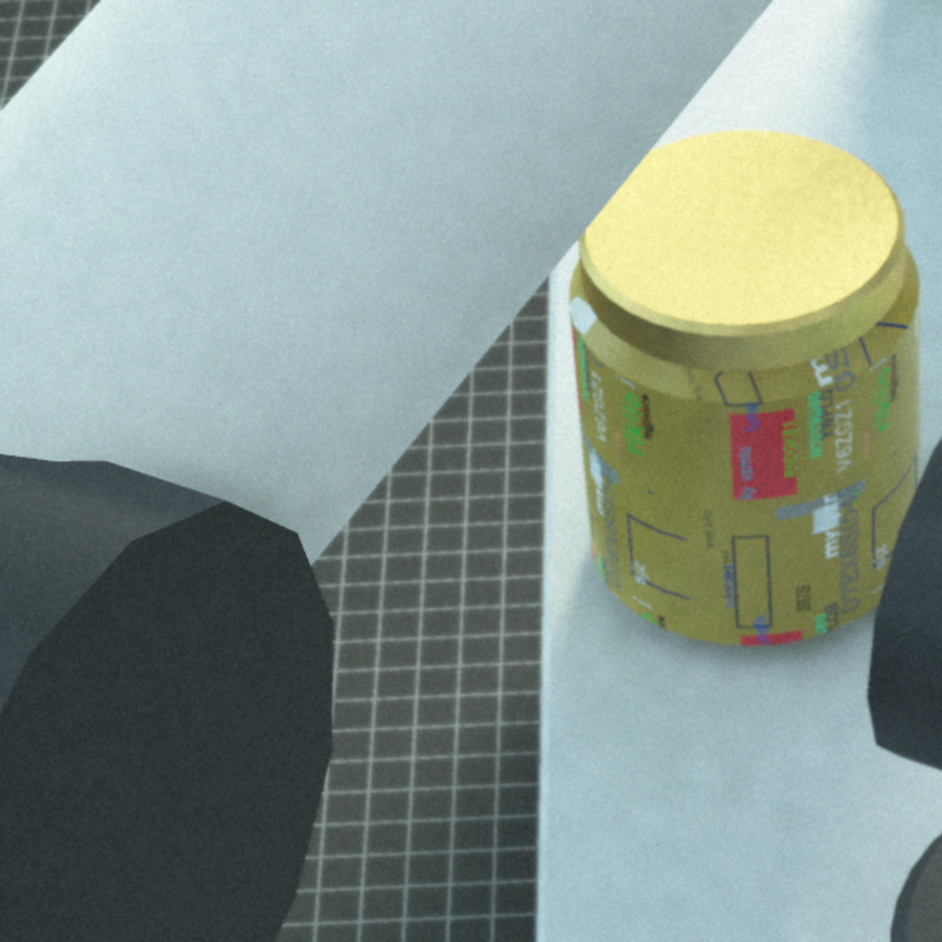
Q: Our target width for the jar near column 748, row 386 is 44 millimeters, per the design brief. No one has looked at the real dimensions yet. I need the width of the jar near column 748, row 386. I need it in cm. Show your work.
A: Distance ~ 89.1 cm
Endpoints: (577, 389), (918, 385)
Span in the image = sqrt((918 - 577)**2 + (389 - 385)**2) = 341 px
Focal length ~ 3600 px
Physical span = distance * span in the image / focal length = 89.1 * 341 / 3600 = 8.4 cm
